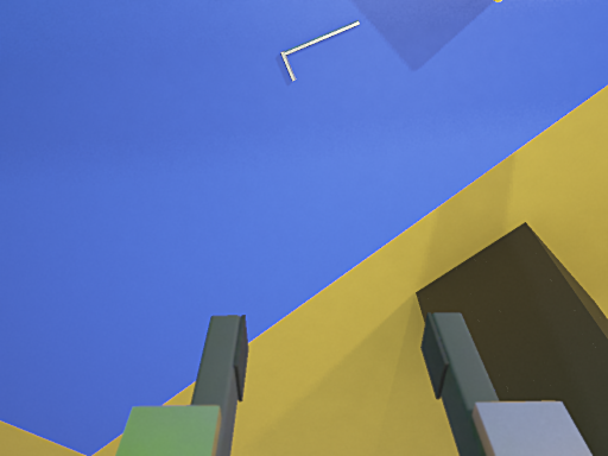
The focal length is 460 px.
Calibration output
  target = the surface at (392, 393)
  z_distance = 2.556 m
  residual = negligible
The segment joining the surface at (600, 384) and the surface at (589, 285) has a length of 0.915 m.
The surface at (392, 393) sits 2.556 m from the camera.
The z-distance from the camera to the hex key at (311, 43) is 0.454 m.
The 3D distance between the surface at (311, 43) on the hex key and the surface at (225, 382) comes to 0.392 m.
